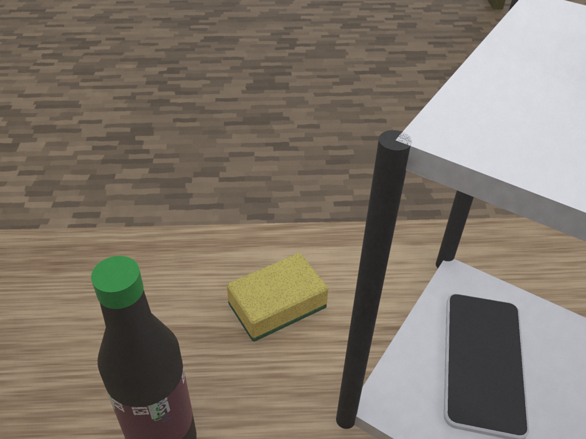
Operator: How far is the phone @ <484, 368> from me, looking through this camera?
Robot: 56.9 cm.
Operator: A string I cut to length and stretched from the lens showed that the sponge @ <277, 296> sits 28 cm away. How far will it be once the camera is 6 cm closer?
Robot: 22 cm.
